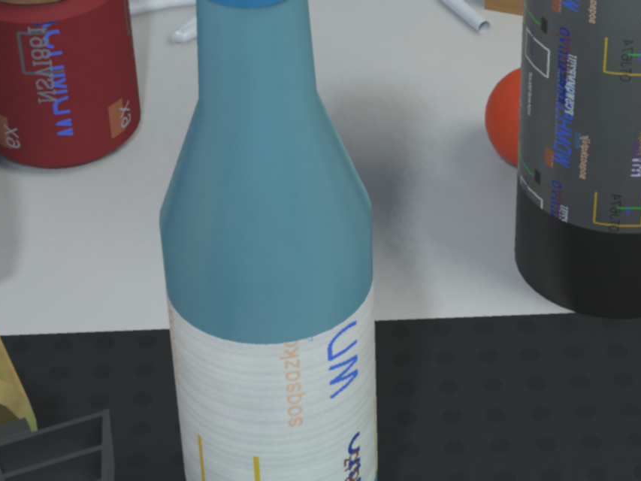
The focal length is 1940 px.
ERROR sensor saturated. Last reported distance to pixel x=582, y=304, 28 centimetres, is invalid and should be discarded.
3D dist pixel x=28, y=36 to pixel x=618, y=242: 24 centimetres
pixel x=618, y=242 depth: 70 centimetres
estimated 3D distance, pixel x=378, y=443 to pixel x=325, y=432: 11 centimetres
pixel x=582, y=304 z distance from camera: 72 centimetres
